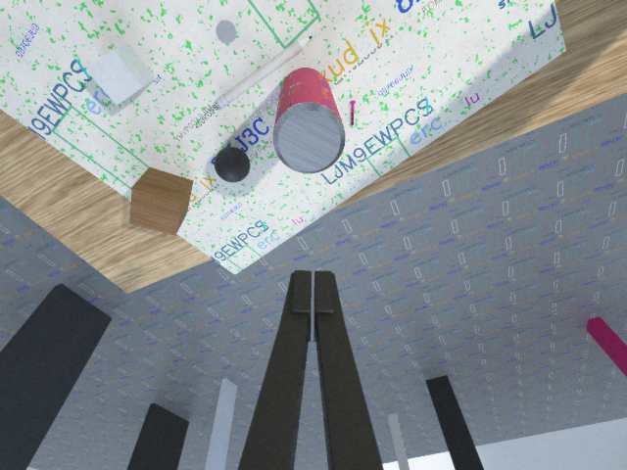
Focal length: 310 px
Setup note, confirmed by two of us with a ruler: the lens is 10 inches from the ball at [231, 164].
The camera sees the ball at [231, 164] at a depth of 10 inches.
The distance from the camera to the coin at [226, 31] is 9 inches.
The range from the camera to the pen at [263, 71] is 9 inches.
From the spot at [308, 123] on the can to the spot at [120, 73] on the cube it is 6 inches.
